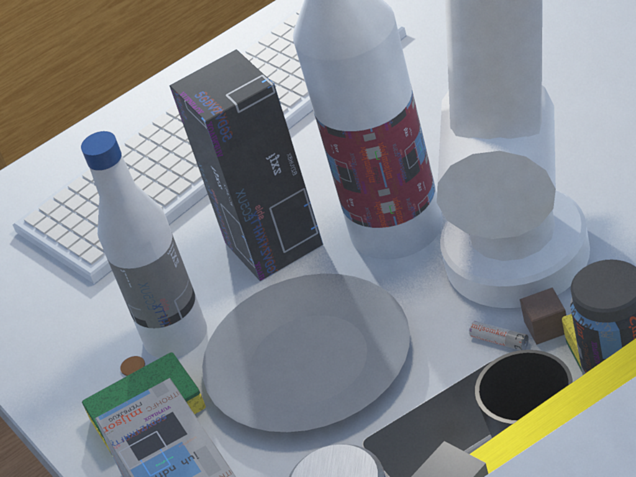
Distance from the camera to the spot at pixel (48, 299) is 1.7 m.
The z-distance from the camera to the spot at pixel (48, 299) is 1.7 m.
